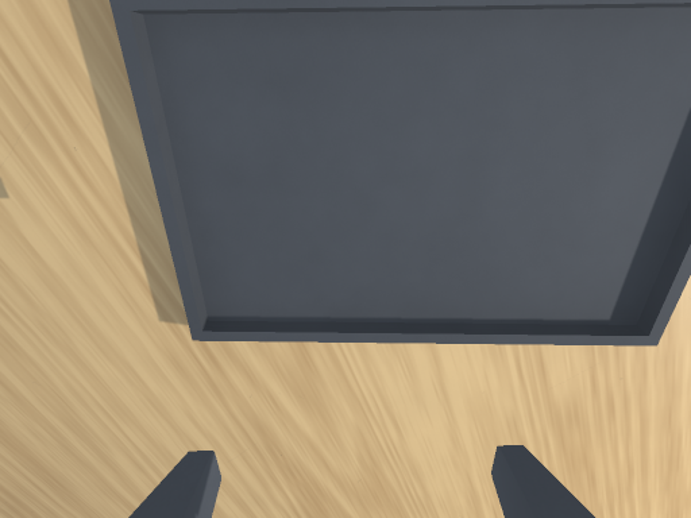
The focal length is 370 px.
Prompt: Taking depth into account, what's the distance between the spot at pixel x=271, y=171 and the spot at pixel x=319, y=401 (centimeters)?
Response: Roughly 17.5 centimeters.

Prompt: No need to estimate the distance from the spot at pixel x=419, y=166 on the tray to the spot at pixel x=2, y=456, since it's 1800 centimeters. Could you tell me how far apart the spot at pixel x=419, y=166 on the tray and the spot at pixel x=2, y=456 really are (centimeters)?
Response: I think there's been a mix-up: it looks like 41.9 centimeters, not 1800 centimeters.

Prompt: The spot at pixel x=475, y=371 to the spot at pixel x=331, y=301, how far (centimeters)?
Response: Roughly 11.7 centimeters.

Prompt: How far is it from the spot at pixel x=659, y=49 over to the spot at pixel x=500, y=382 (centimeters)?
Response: Roughly 21.1 centimeters.

